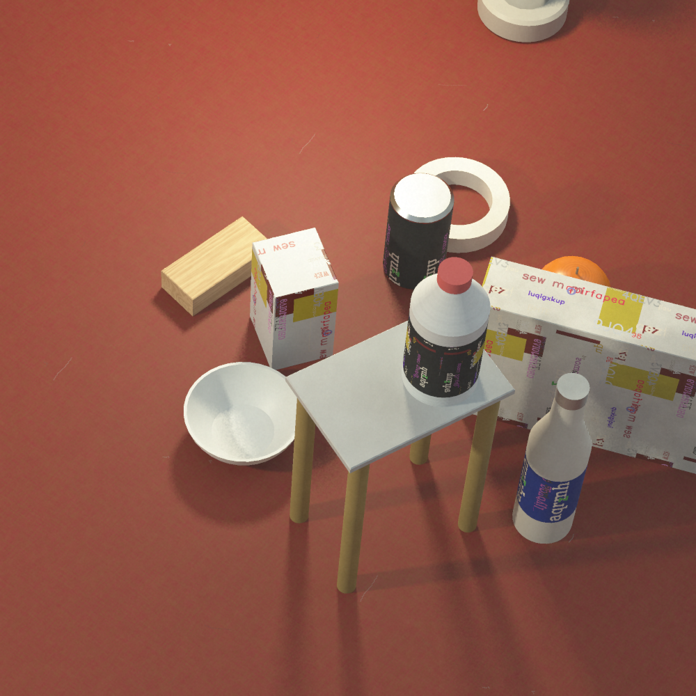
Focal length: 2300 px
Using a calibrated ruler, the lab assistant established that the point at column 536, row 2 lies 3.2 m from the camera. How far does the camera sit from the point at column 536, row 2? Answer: 3.2 m
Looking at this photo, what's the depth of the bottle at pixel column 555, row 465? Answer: 2.6 m
